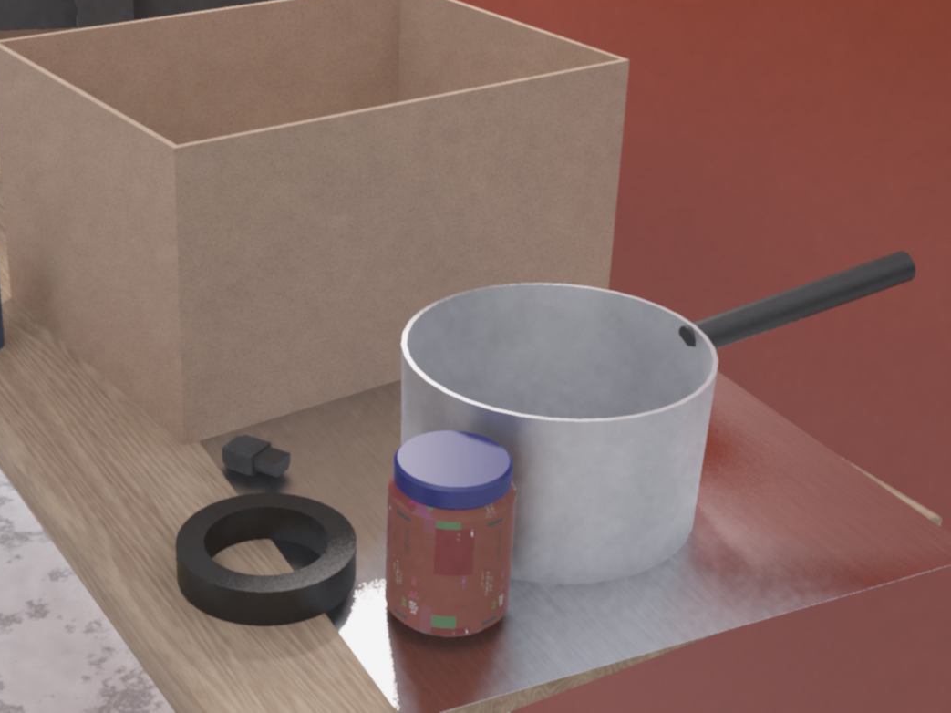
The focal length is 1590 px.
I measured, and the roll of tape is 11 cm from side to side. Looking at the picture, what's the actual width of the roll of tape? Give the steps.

Real span ≈ 11.0 cm, as given
No estimate is needed, so the answer is 11.0 cm.
